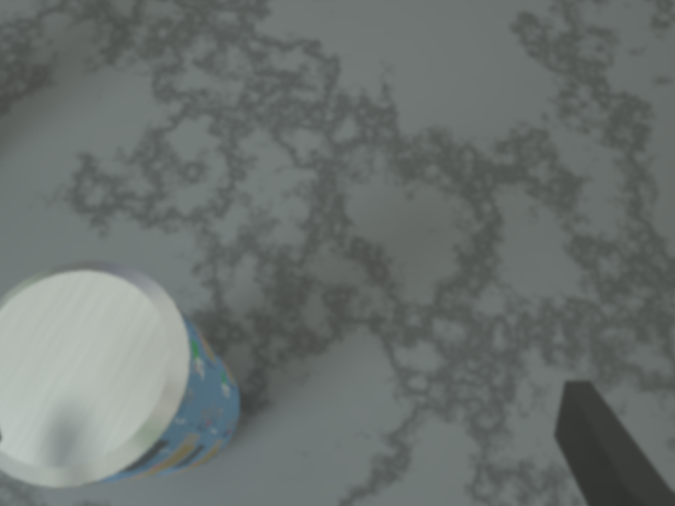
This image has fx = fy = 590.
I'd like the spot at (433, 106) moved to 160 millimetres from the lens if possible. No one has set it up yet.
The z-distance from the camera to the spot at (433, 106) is 323 millimetres.
